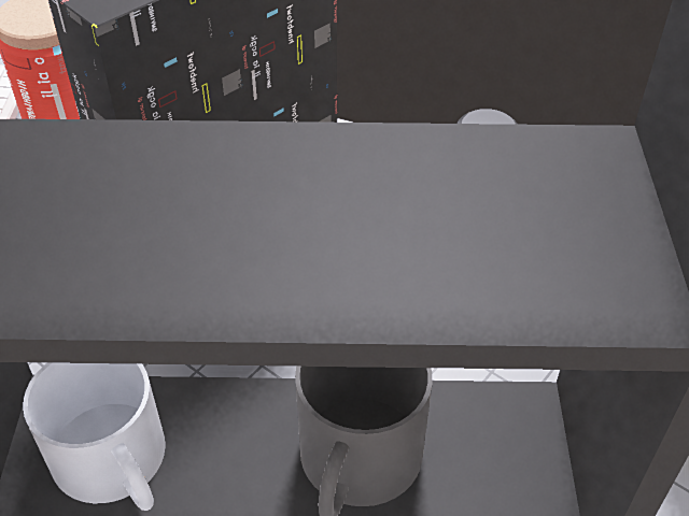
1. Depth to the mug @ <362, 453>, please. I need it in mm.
579
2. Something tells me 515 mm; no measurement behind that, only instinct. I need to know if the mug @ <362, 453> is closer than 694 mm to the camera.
yes
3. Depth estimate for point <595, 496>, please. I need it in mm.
588
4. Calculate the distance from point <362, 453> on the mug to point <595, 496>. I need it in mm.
157
